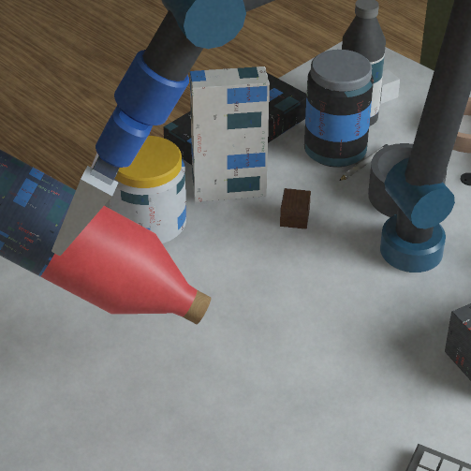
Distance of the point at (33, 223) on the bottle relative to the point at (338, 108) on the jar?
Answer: 472 millimetres.
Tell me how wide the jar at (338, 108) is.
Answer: 80 millimetres.
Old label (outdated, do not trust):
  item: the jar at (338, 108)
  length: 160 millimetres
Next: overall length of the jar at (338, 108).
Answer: 149 millimetres.
